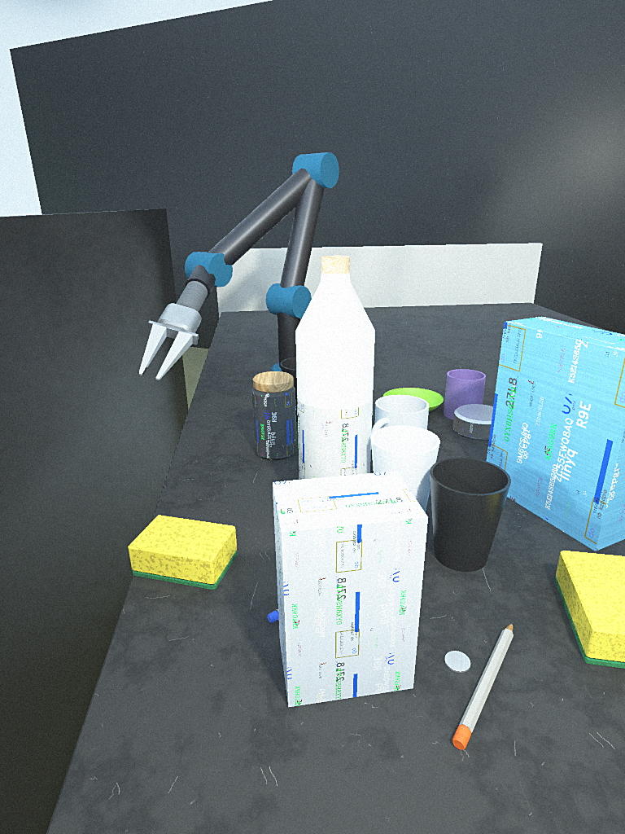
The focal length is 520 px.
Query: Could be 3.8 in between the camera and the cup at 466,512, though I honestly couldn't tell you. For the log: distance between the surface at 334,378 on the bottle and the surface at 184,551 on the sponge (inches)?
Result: Just about 9.3 in.
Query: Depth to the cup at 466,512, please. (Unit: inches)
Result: 20.2 in, roughly.
